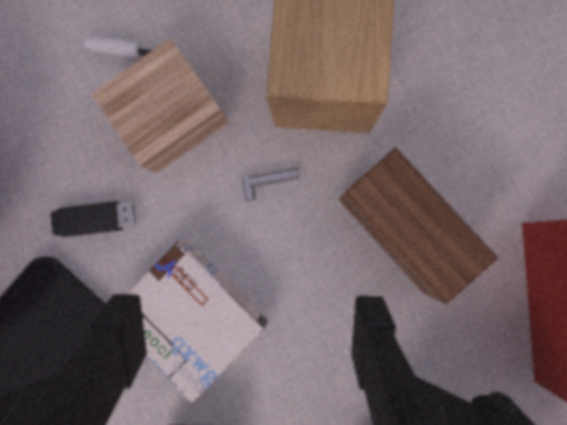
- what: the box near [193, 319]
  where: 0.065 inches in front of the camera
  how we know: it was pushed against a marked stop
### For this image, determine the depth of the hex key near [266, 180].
Estimated at 9.4 inches.

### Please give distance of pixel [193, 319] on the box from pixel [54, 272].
That's roughly 3.6 inches.

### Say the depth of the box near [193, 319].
I think there's been a mix-up: it looks like 8.6 inches, not 0.065 inches.

